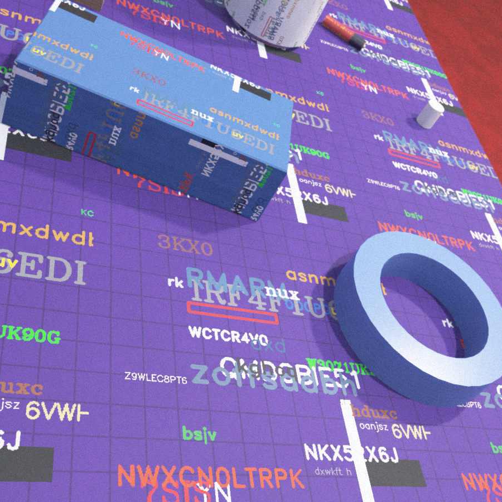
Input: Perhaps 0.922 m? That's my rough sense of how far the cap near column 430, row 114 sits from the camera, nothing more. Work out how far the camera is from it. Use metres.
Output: 0.582 m
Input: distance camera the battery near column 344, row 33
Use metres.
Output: 0.624 m
